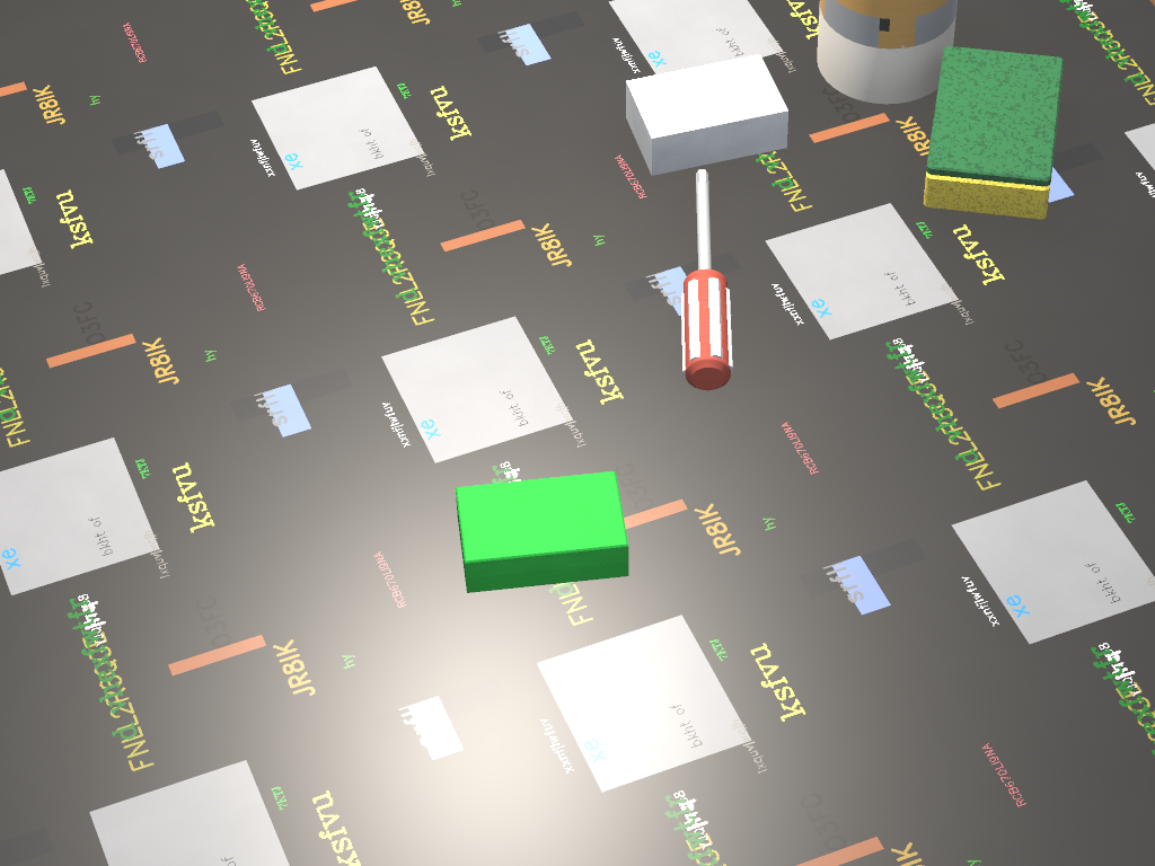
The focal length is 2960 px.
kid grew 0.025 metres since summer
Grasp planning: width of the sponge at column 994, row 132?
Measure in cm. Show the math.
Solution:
Distance ≈ 158.7 cm
Opposite edges: (933, 126), (1055, 138)
Size in the image = √((1055 - 933)² + (138 - 126)²) = 123 px
Physical size = distance · size in the image / focal length = 158.7 · 123 / 2960 = 6.6 cm
